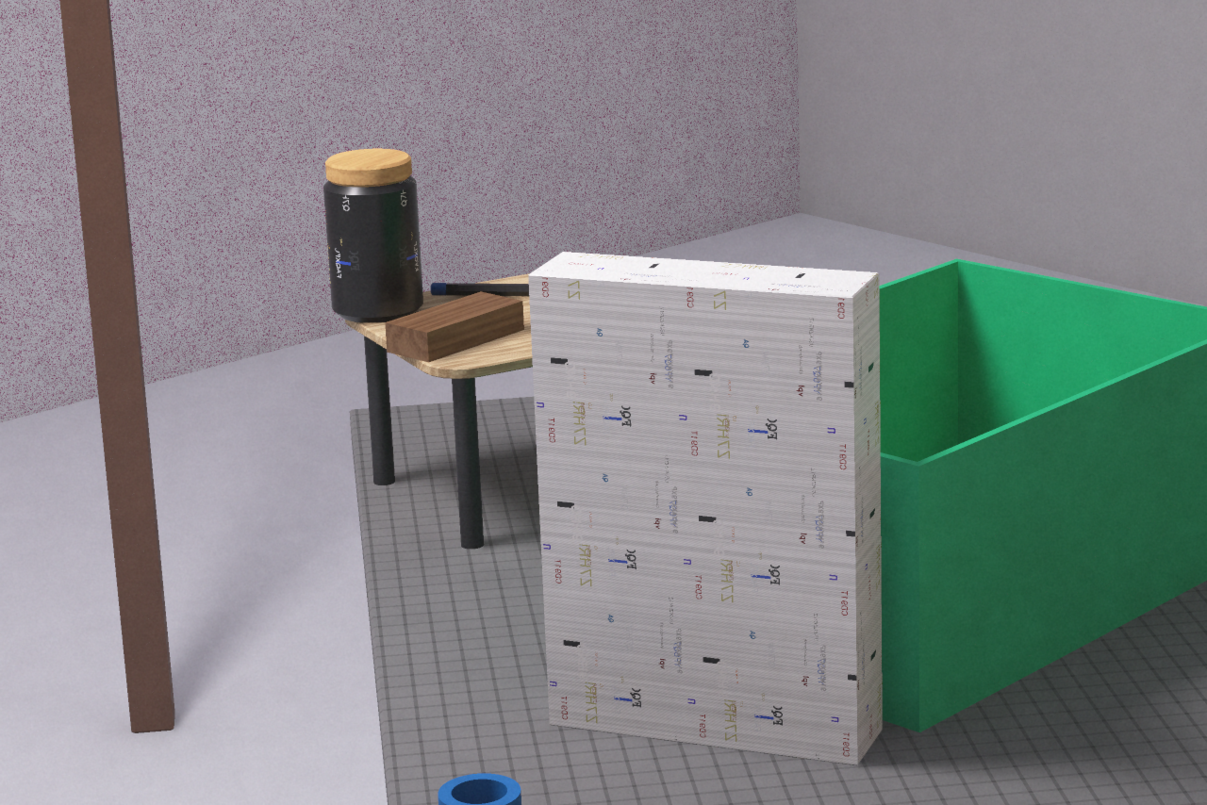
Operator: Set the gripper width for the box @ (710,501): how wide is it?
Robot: 20 cm
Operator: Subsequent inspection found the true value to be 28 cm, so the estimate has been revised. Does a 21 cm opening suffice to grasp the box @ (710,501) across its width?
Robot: no
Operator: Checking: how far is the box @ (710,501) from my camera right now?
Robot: 224 cm
